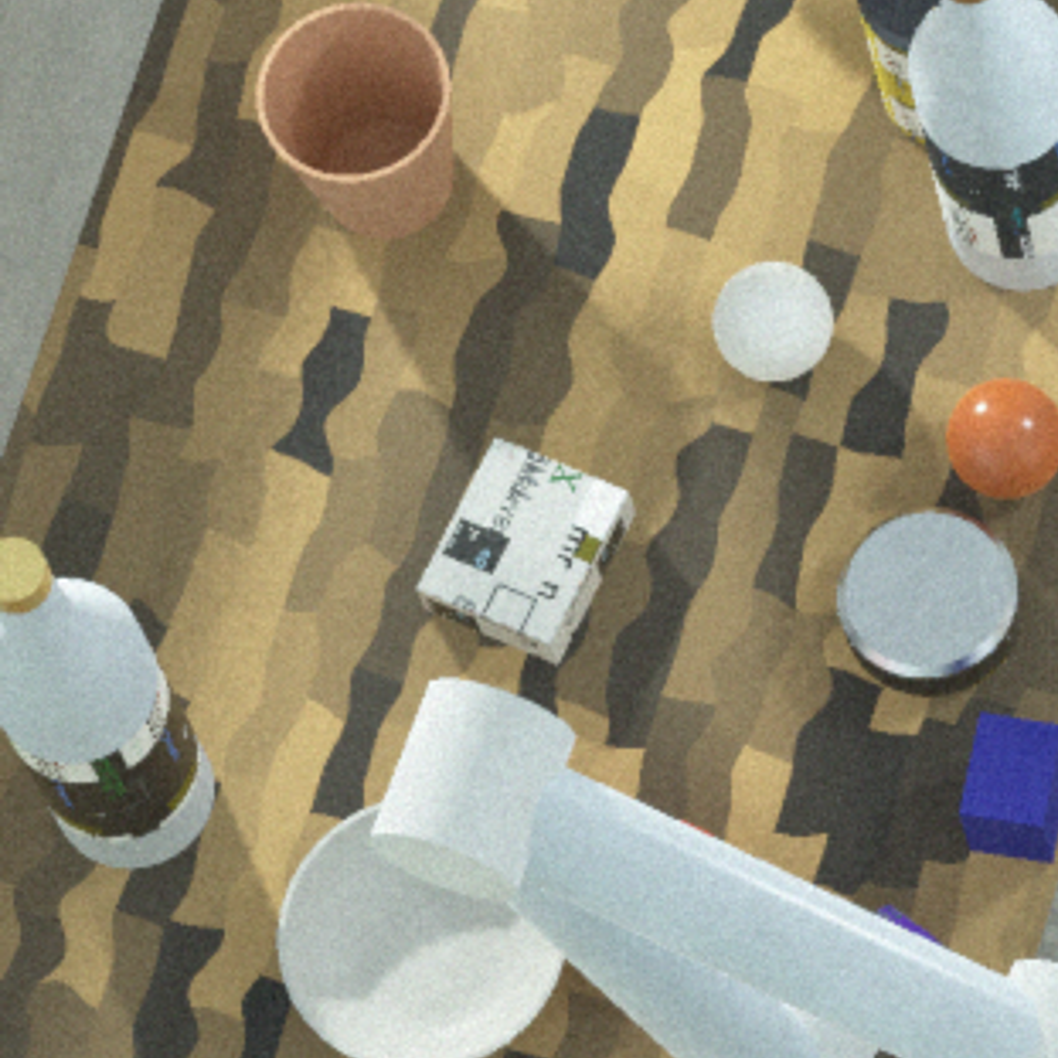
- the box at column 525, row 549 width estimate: 0.08 metres.
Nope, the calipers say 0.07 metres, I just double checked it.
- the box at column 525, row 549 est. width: 0.07 metres.
